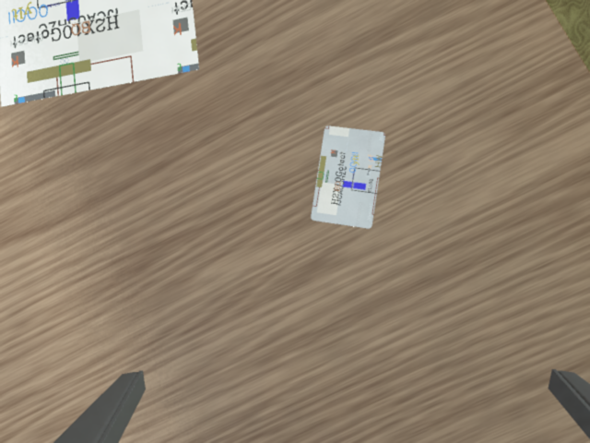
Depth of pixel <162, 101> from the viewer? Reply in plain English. Approximately 401 mm.
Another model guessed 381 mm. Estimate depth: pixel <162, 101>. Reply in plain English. I'd estimate 401 mm.
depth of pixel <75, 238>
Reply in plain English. 403 mm from the camera.
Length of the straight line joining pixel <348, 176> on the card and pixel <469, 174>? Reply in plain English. They're about 103 mm apart.
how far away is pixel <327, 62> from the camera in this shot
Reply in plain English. The camera is 382 mm from pixel <327, 62>.
